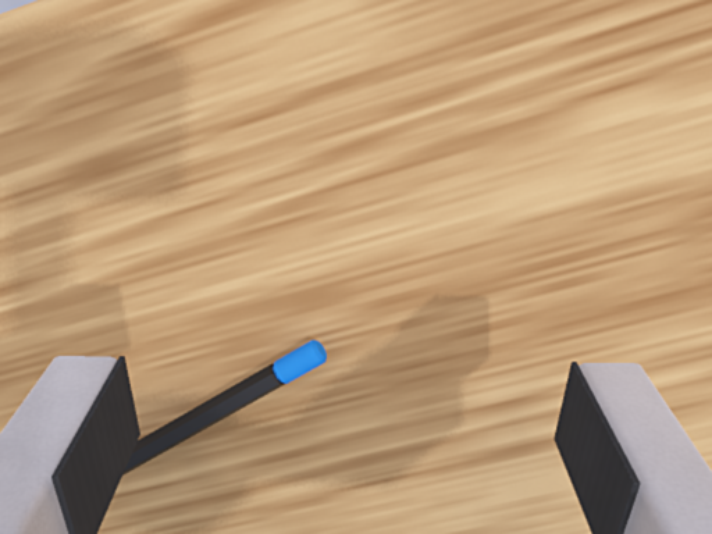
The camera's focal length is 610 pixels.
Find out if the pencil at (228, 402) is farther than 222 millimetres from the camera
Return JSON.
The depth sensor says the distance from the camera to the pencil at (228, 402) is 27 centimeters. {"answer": true}
